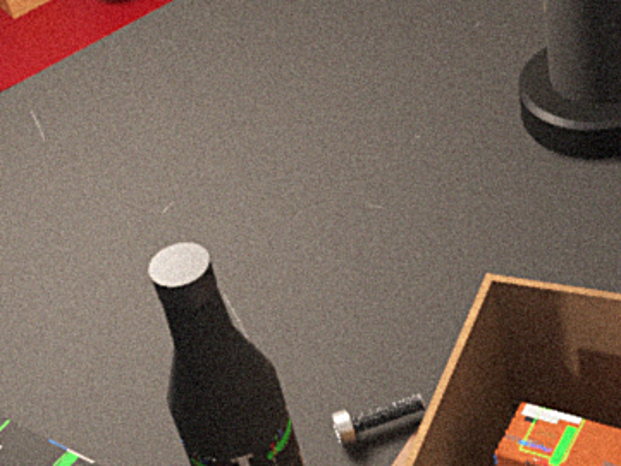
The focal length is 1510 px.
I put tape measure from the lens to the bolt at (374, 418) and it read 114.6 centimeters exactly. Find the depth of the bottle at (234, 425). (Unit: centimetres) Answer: The camera is 96.1 centimeters from the bottle at (234, 425).
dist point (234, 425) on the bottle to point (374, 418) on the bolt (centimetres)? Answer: Straight line: 20.9 centimeters.
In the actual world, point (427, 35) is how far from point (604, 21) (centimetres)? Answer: Straight line: 28.5 centimeters.
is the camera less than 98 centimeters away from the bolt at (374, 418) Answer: Nope.
